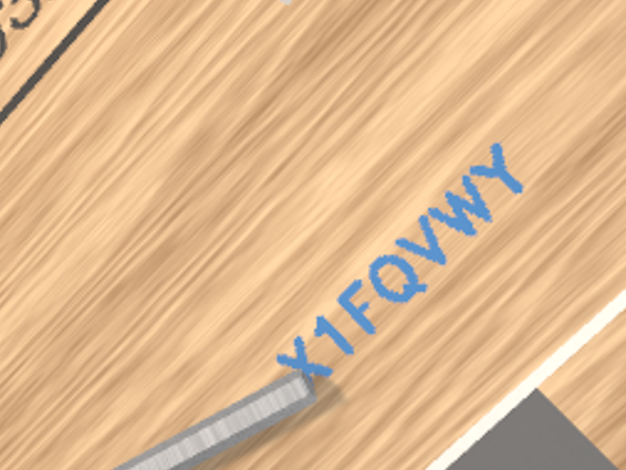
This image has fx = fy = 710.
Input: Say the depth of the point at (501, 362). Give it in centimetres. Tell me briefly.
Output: Roughly 11.2cm.
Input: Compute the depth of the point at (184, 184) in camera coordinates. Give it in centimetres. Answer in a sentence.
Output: The camera is 12.8cm from the point at (184, 184).
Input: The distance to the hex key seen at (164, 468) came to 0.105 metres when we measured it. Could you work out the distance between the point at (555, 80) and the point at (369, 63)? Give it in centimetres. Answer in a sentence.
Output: It comes to 2.7cm.
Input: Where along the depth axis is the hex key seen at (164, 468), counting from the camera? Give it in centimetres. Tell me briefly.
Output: According to the information above, 10.5cm.
